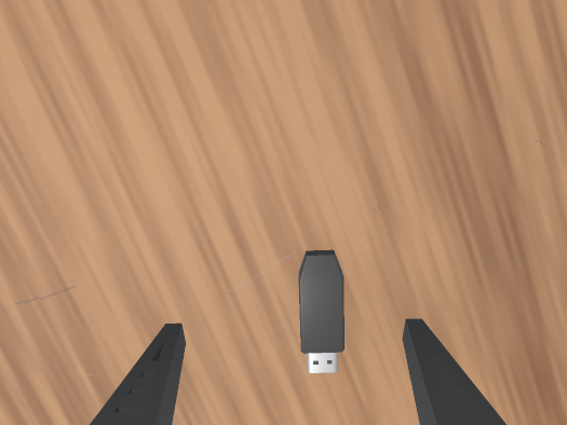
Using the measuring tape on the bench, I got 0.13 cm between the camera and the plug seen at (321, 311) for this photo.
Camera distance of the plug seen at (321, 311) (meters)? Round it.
I think there's been a mix-up: it looks like 0.13 meters, not 0.13 cm.
